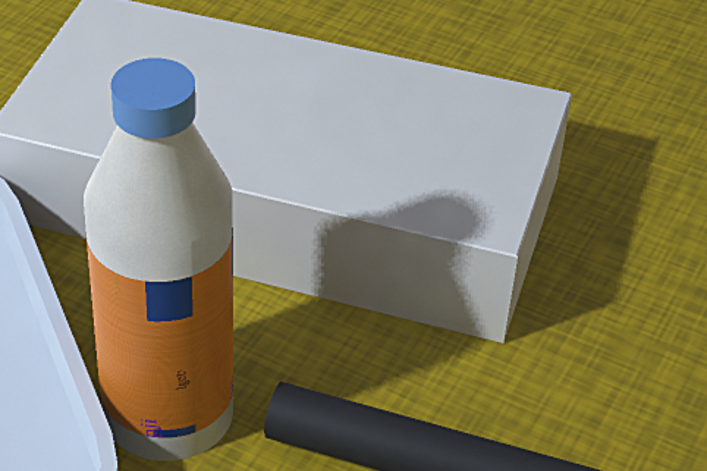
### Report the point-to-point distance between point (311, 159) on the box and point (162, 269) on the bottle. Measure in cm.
15.4

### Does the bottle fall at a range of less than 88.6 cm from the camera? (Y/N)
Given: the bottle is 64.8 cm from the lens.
Y

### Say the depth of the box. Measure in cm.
79.1

